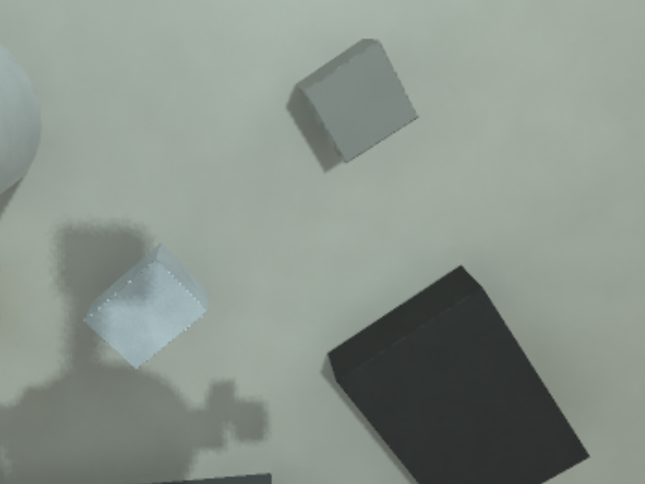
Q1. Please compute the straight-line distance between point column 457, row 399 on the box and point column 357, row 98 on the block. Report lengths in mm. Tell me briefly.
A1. 167 millimetres or so.

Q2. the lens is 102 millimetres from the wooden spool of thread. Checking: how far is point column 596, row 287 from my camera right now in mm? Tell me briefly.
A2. Roughly 372 millimetres.

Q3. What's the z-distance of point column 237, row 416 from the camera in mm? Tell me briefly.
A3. I'd estimate 367 millimetres.

